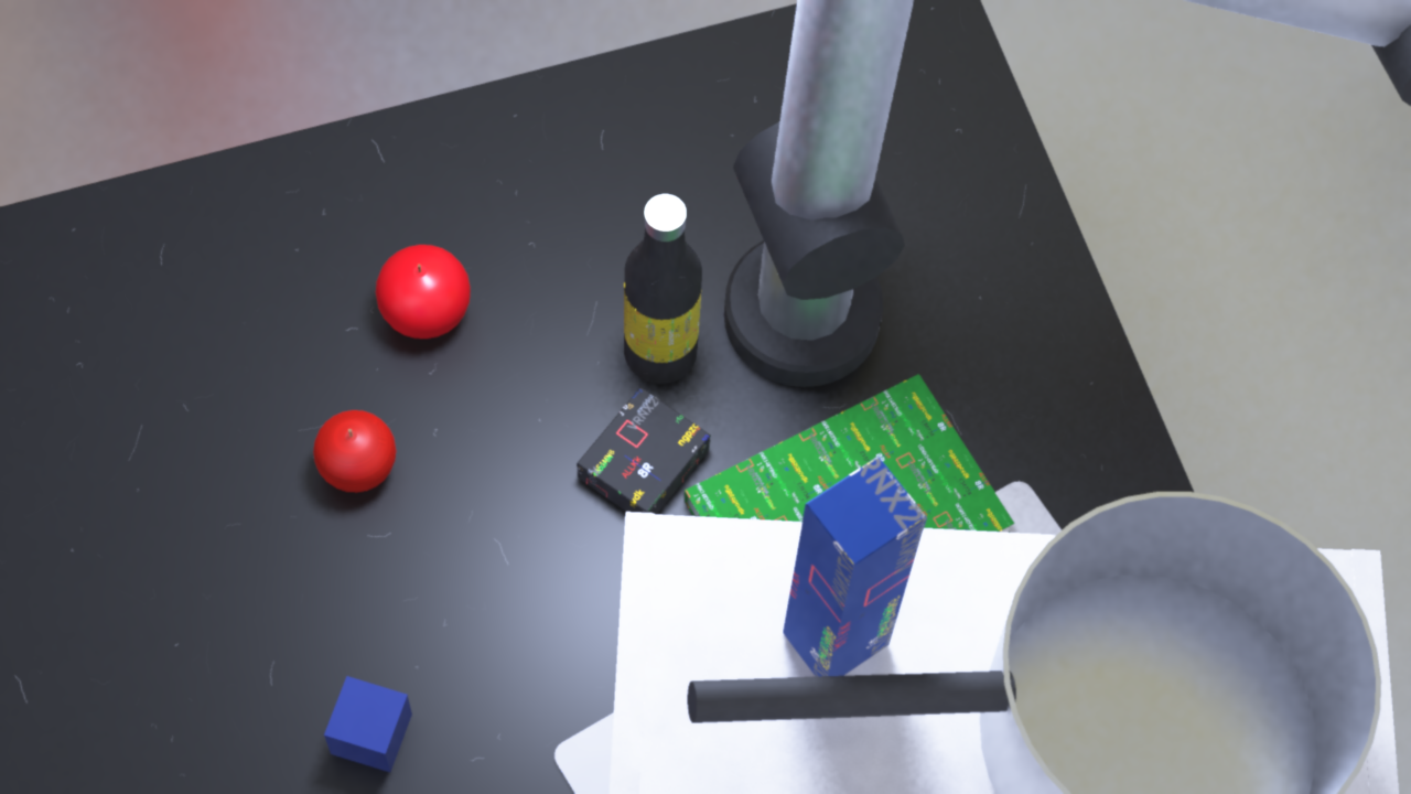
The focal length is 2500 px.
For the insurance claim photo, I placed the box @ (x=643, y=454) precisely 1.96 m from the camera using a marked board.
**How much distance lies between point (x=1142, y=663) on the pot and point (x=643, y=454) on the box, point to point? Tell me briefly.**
From point (x=1142, y=663) on the pot to point (x=643, y=454) on the box it is 0.62 m.

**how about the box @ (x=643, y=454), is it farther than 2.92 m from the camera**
Nope

